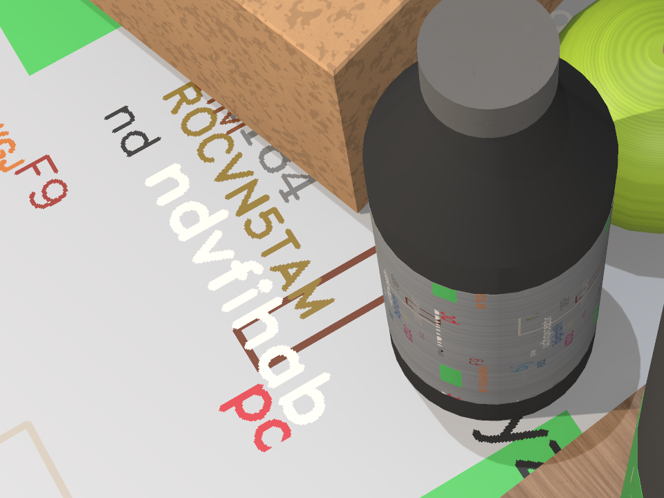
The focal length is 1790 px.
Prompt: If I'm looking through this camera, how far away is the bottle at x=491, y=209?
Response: Approx. 39.7 centimetres.

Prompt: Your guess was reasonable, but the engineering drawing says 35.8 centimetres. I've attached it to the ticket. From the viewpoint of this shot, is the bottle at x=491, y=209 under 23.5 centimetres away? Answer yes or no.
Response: No.

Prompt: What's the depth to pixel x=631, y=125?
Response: Approx. 43 centimetres.

